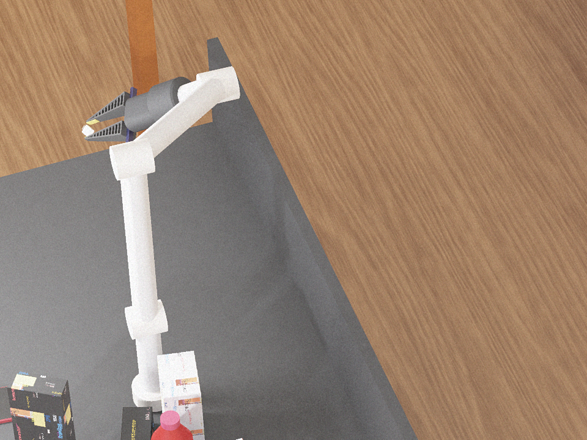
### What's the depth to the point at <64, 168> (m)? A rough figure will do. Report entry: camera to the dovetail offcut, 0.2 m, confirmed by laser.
~5.2 m

